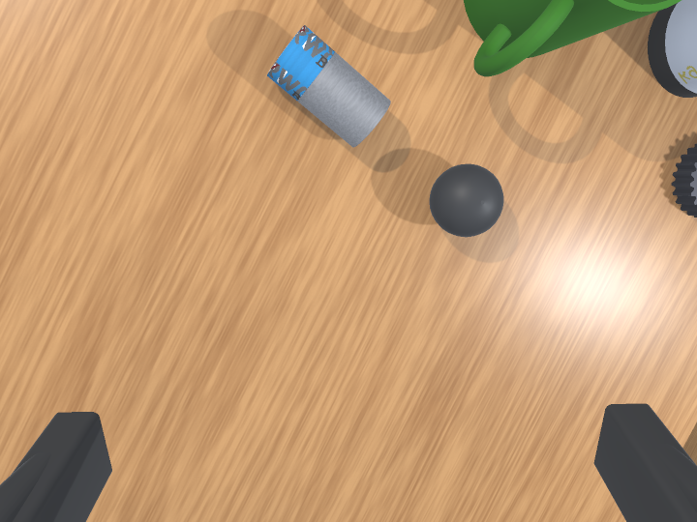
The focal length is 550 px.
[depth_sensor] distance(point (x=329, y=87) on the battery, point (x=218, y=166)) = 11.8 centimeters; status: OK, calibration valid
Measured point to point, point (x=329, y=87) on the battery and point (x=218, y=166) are 11.8 centimeters apart.
